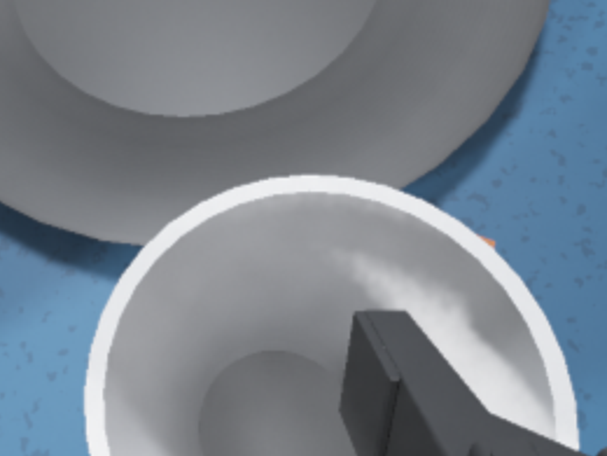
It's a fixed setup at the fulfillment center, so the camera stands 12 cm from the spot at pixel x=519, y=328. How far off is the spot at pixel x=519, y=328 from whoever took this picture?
12 cm

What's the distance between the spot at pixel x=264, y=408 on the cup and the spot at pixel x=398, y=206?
10.5 cm

